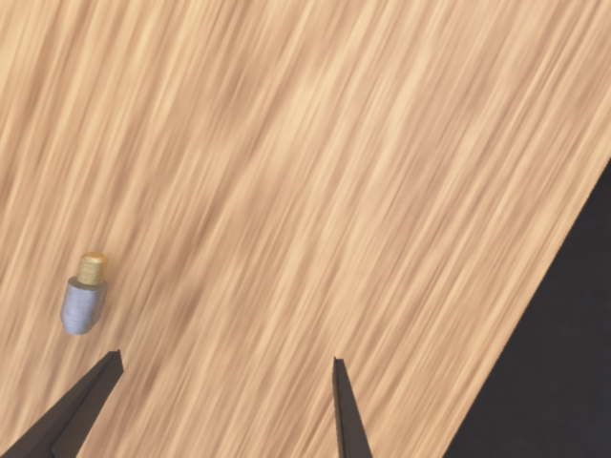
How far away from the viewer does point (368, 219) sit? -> 0.184 m
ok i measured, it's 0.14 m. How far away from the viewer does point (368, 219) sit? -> 0.14 m
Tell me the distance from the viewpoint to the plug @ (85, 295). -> 0.126 m
